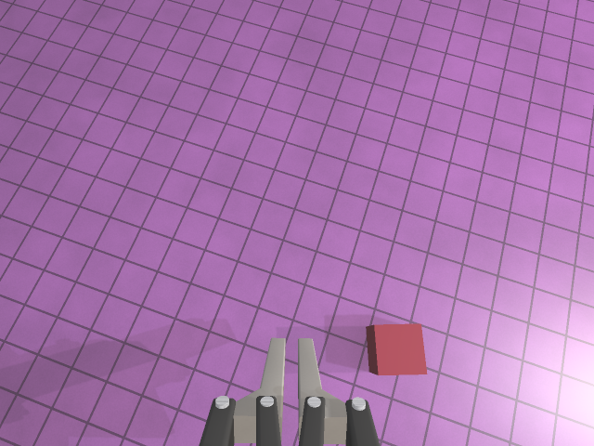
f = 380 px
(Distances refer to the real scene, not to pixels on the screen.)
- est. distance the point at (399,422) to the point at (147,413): 5.3 in
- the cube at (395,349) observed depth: 7.4 in
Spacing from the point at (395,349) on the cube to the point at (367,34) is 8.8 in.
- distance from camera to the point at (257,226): 9.3 in
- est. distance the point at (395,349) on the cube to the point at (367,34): 8.8 in
